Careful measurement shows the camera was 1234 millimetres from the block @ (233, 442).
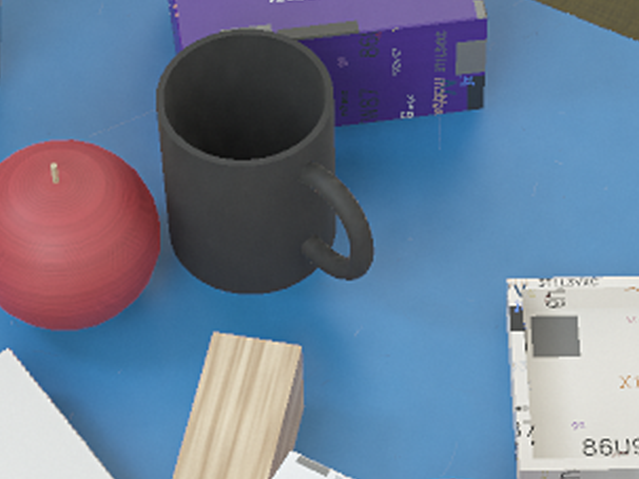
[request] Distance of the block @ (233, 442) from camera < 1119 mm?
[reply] No
